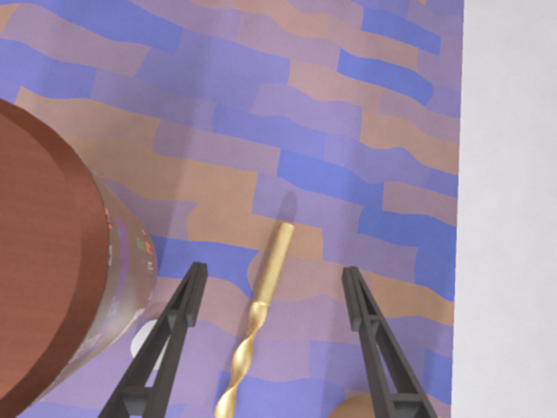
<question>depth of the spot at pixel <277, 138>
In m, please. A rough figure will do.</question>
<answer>0.2 metres.</answer>
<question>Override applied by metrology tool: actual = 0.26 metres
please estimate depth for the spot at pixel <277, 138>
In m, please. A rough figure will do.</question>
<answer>0.26 metres.</answer>
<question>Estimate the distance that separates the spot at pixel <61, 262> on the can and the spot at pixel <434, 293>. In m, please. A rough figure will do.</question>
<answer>0.26 metres.</answer>
